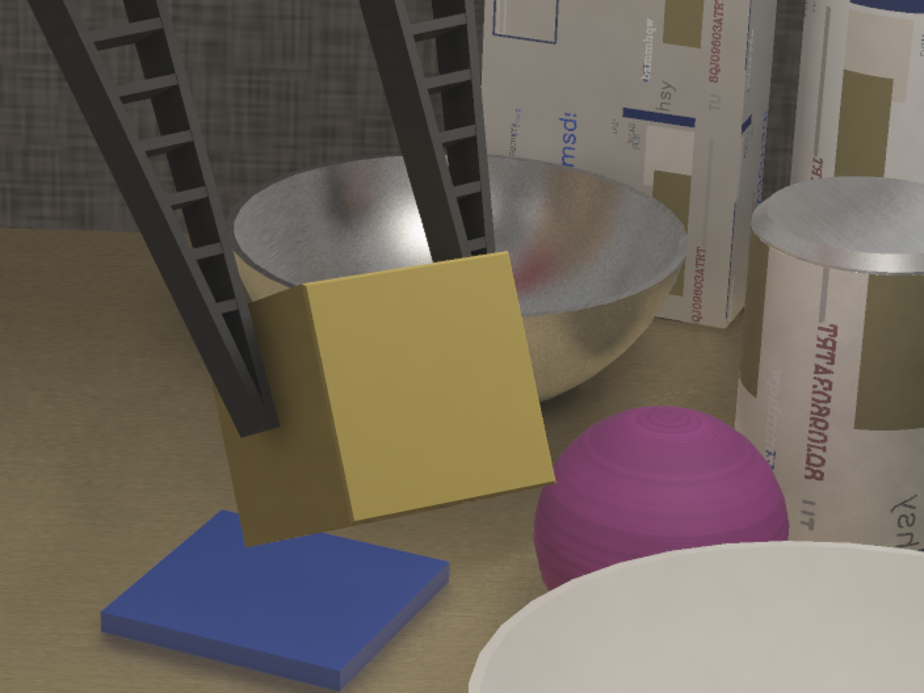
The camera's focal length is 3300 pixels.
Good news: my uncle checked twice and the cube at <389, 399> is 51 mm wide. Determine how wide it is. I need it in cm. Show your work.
Physical size = 5.1 cm (as stated)
No estimate is needed, so the answer is 5.1 cm.
